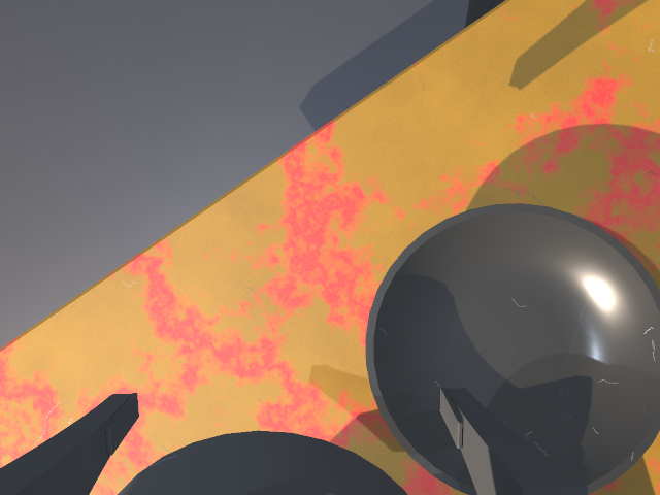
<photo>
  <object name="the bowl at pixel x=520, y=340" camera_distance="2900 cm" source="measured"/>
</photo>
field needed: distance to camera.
2900 cm can't be right. It looks like about 20.9 cm.

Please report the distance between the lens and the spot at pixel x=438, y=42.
108.3 cm

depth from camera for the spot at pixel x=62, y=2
123.2 cm

